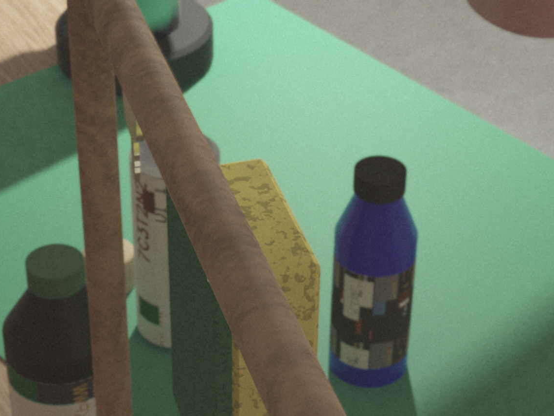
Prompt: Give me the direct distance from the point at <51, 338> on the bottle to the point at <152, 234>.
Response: 12.7 cm.

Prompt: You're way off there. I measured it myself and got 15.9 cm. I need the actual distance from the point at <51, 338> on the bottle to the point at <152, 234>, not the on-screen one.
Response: 15.9 cm.

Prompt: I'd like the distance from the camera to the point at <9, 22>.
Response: 158.3 cm.

